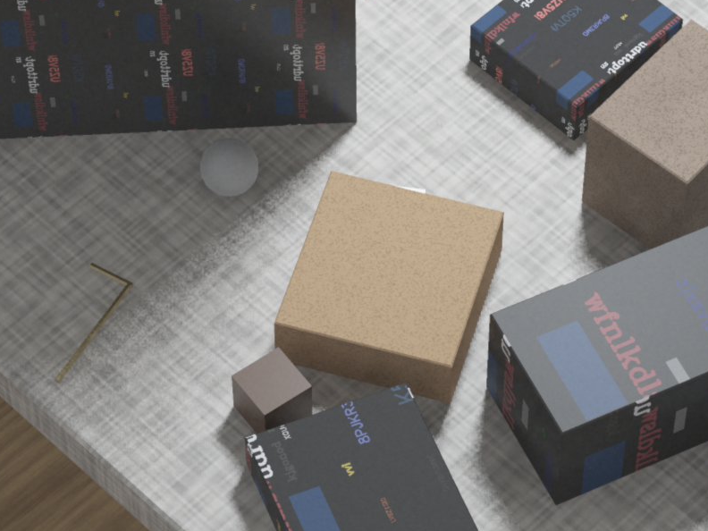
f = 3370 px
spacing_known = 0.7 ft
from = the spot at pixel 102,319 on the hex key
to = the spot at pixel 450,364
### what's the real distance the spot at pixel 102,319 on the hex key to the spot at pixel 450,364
0.7 ft.

